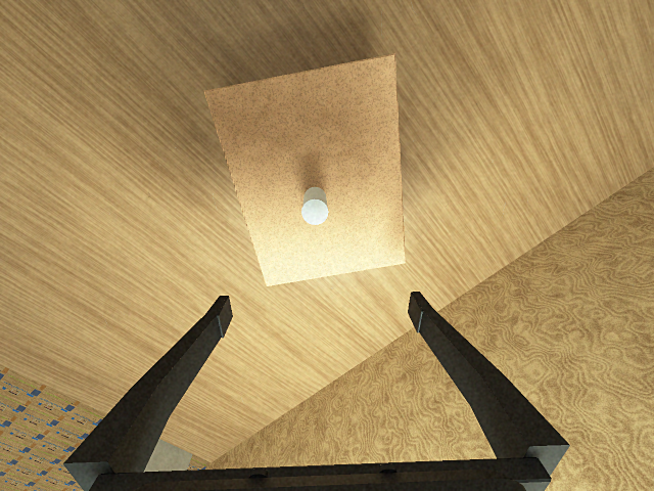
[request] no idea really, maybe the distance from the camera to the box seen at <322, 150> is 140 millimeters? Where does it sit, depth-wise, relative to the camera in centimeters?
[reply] Looks like 16.4 cm.
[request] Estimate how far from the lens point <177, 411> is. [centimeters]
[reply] Roughly 36.9 cm.
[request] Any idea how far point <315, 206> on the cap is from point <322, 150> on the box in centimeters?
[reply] Around 4.1 cm.
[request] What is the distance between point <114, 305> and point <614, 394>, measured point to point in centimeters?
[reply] That's roughly 43.7 cm.
